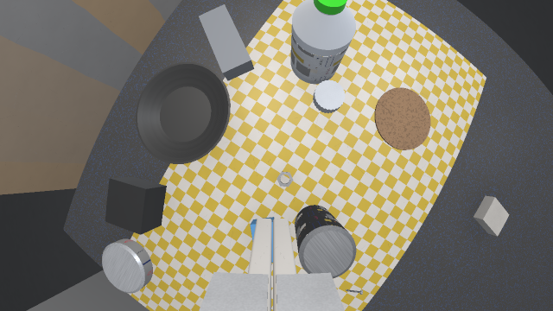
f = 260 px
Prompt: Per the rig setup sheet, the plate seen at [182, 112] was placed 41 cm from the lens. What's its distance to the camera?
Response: 41 cm

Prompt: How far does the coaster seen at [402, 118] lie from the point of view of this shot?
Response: 40 cm

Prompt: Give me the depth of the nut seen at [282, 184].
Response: 39 cm

